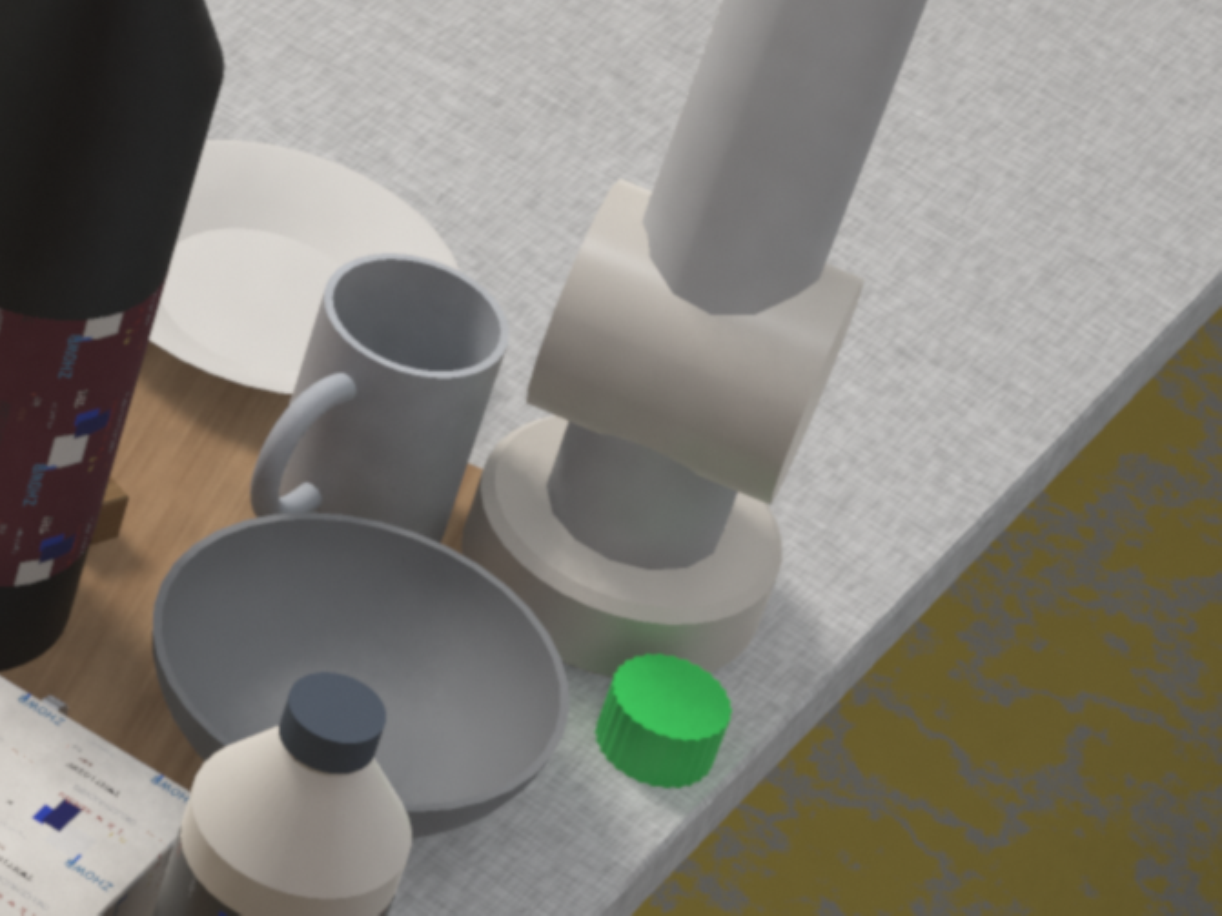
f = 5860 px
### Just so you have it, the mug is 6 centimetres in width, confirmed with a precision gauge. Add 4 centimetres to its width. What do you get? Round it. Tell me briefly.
That would be 10 centimetres.

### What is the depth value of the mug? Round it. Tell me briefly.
The camera is 186 centimetres from the mug.

